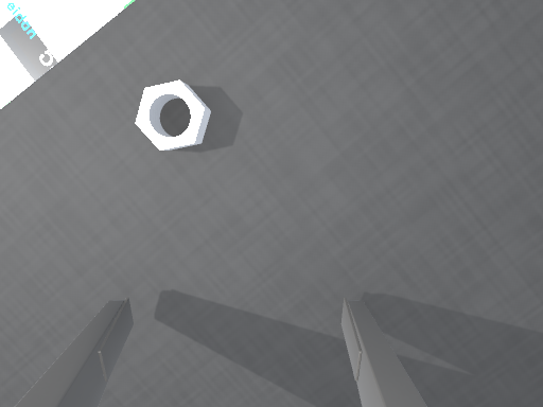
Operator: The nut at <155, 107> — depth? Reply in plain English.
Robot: Approximately 4.8 inches.
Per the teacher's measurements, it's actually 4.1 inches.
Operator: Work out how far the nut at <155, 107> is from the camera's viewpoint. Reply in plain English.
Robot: From what you told me, 4.1 inches.
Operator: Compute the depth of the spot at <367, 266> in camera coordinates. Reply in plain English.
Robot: 4.5 inches.
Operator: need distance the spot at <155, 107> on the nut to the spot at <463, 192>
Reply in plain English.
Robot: Straight line: 3.5 inches.
